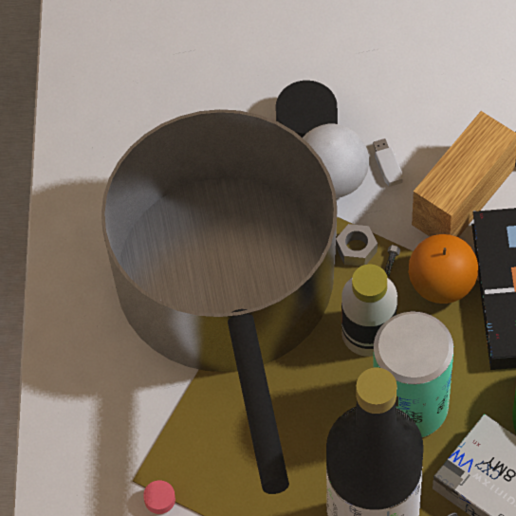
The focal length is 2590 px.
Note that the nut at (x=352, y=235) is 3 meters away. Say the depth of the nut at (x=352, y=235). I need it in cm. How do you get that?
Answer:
Depth ≈ 300.0 cm (given)
Answer: 300.0 cm
